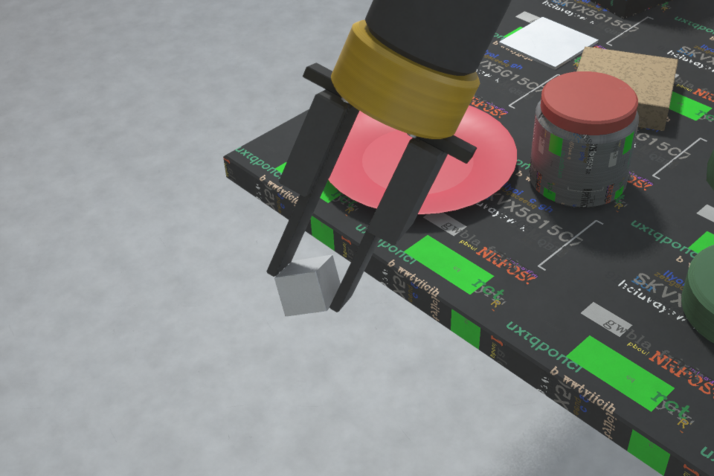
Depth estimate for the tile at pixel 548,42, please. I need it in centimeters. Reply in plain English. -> The tile at pixel 548,42 sits about 108 cm away.
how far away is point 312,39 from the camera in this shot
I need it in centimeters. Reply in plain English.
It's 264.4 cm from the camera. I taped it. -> It's 264.4 cm away.
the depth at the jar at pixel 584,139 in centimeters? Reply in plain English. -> Depth: 80.8 cm.
